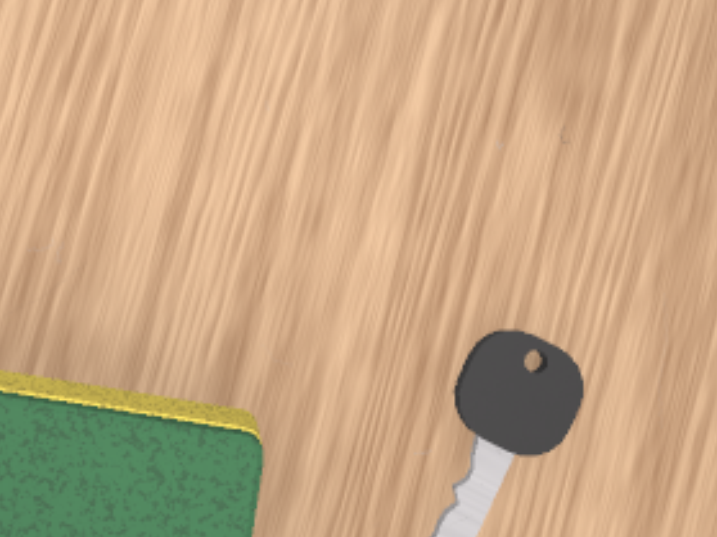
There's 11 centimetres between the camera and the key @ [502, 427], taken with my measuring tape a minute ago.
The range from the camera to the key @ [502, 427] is 11 centimetres.
